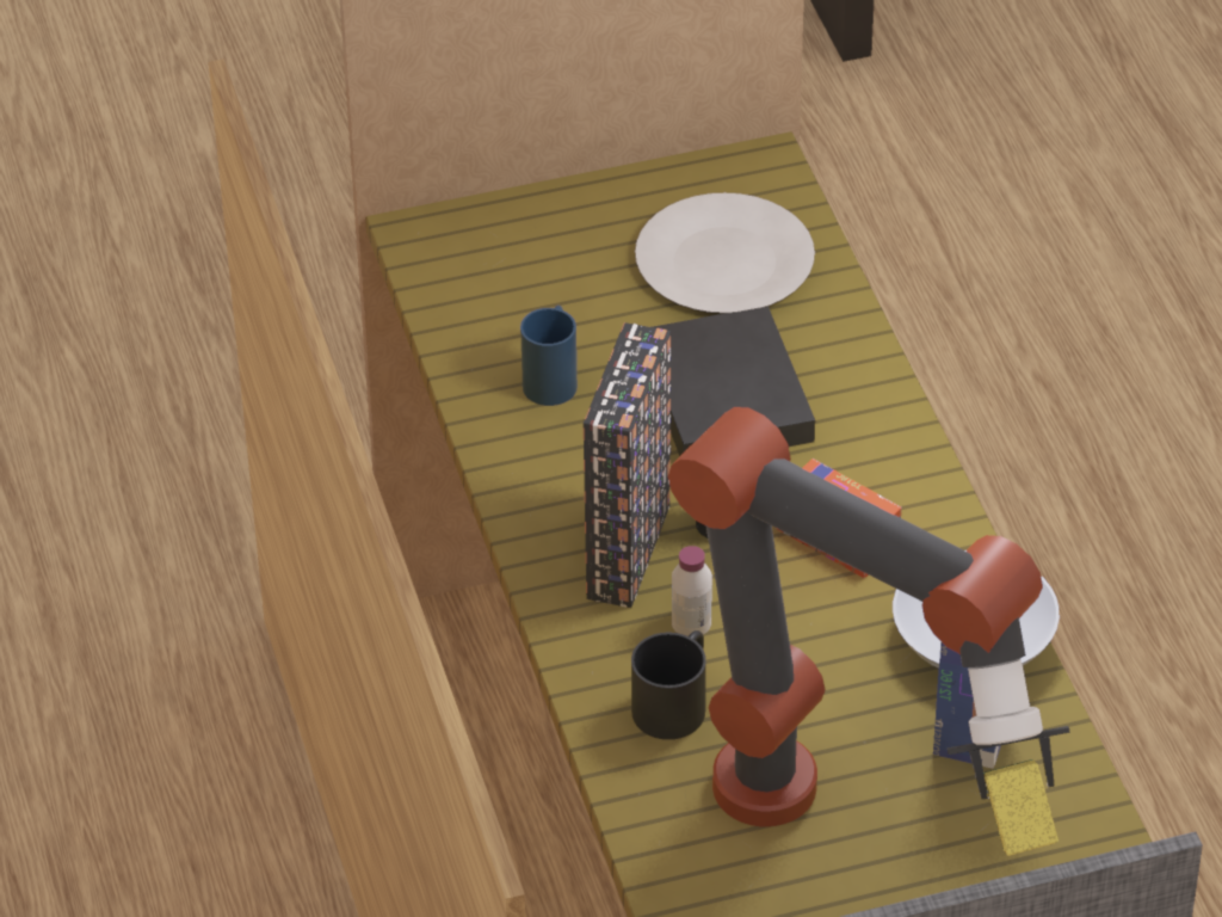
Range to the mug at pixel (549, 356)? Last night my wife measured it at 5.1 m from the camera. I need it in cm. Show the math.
Distance = 510.0 cm, as given
No estimate is needed, so the answer is 510.0 cm.
